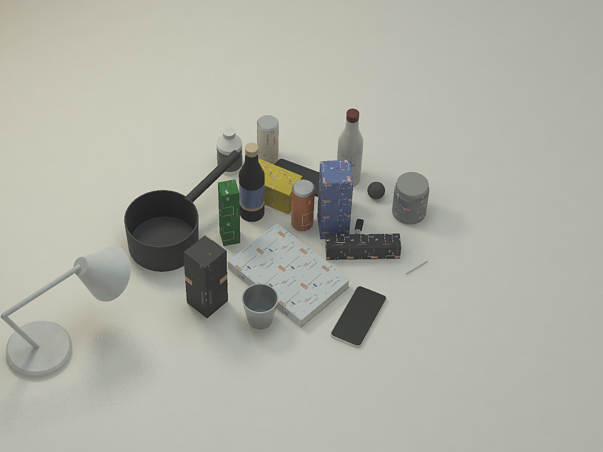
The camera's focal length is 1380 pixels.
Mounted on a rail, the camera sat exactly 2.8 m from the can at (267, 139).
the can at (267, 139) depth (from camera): 2.8 m
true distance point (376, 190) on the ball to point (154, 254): 0.5 m
